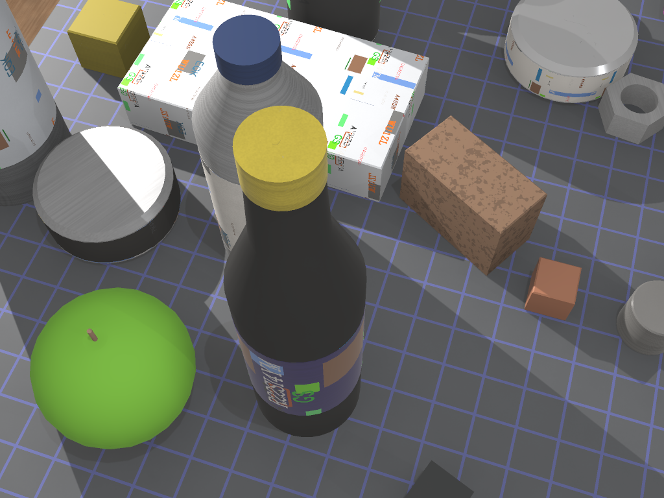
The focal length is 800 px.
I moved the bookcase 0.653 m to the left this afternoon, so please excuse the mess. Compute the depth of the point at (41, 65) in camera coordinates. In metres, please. about 0.575 m
